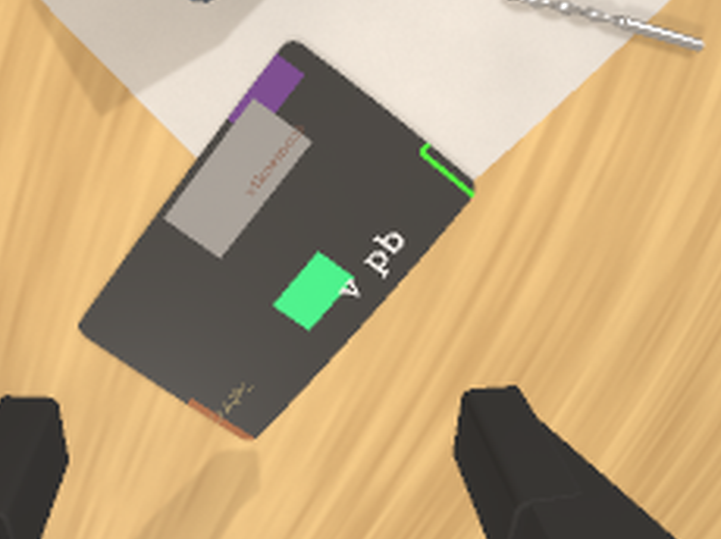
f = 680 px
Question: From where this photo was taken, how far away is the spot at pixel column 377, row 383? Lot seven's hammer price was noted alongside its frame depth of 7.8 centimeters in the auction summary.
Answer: Approximately 16.8 centimeters.

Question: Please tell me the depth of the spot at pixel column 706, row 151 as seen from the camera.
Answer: 15.6 centimeters, roughly.

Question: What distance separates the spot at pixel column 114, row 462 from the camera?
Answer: Roughly 16.9 centimeters.

